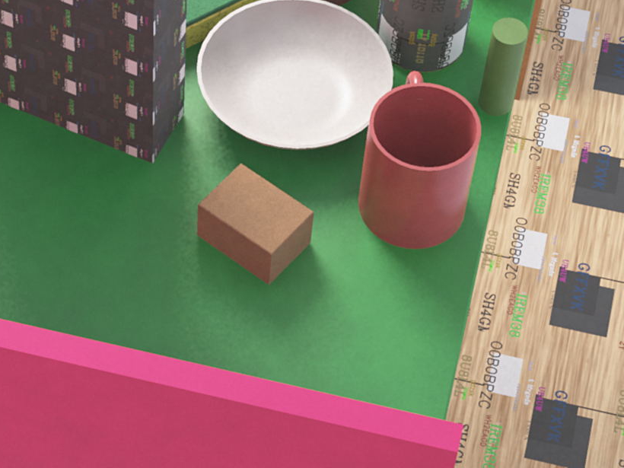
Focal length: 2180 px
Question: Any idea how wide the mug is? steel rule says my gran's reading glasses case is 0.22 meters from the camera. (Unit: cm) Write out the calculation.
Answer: Depth: about 163.1 cm
Endpoints: (365, 150), (472, 172)
Span in the image = sqrt((472 - 365)^2 + (172 - 150)^2) = 109 px
Actual span = depth * span in the image / focal length = 163.1 * 109 / 2180 = 8.2 cm
